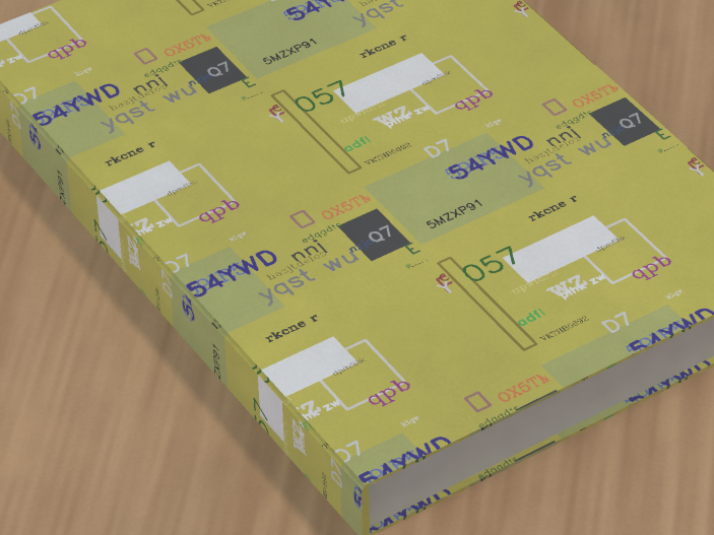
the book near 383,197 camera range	0.819 metres.
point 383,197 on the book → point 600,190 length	0.055 metres.
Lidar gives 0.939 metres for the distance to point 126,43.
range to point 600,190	0.889 metres.
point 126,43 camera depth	0.939 metres.
